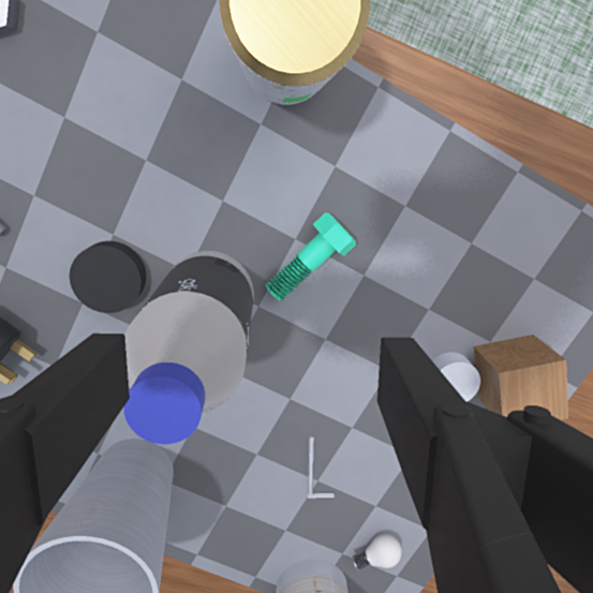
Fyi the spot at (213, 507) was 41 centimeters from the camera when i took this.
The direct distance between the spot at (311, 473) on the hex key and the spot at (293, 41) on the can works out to 31.6 centimeters.
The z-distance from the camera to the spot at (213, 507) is 41 centimeters.
